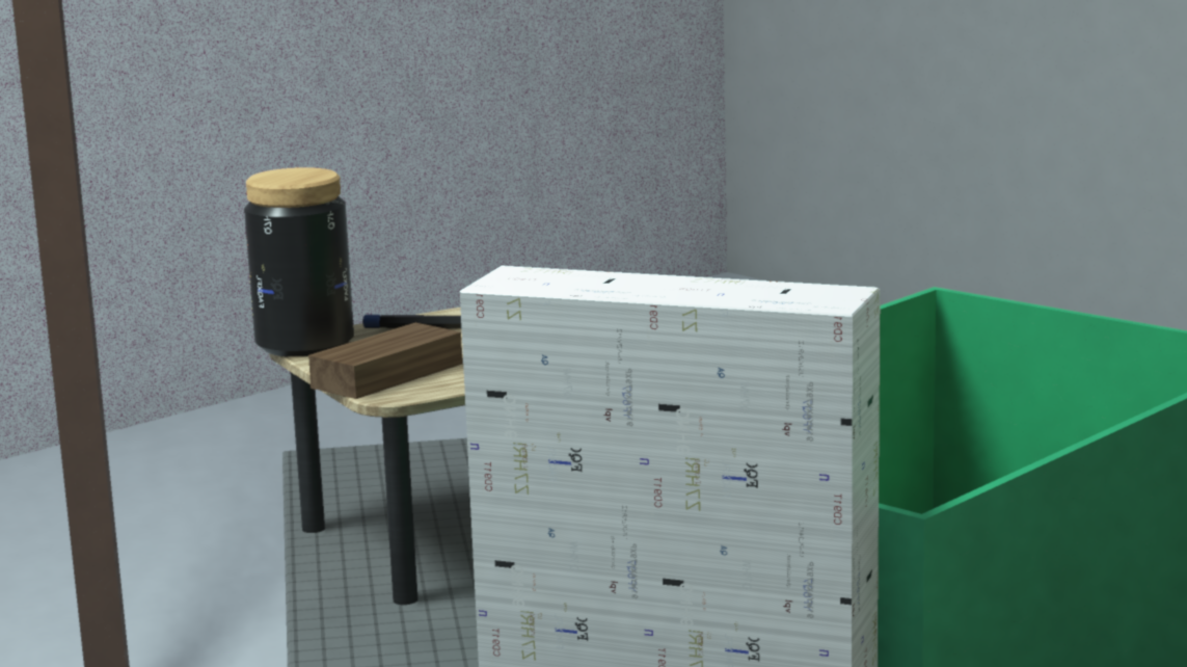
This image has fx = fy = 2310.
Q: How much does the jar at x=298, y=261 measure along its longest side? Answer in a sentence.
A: It's about 12.6 cm long.
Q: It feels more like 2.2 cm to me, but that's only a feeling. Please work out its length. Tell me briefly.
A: close to 12.6 cm
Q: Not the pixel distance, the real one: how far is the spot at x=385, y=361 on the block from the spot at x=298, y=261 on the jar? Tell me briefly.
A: Roughly 11 cm.
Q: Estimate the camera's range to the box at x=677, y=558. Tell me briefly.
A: Roughly 112.6 cm from the viewpoint.
